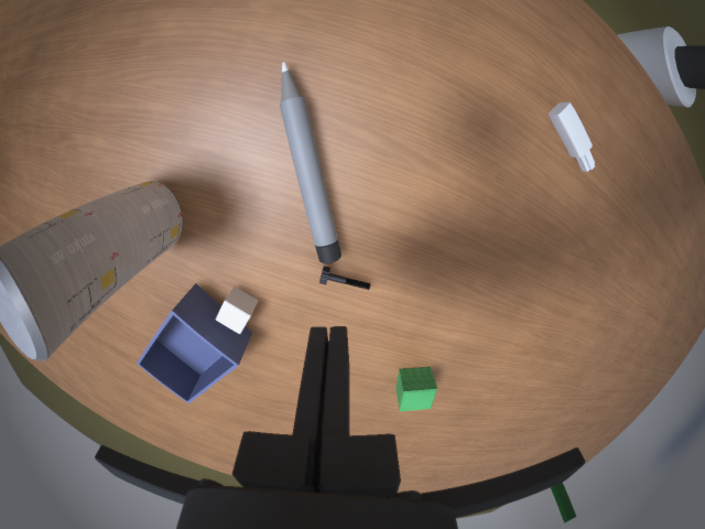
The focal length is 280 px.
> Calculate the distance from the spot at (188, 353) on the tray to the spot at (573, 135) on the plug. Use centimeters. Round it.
36
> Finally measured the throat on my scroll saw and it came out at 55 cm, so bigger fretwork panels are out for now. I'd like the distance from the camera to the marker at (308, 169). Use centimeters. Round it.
15
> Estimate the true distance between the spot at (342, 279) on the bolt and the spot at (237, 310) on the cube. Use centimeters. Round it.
8
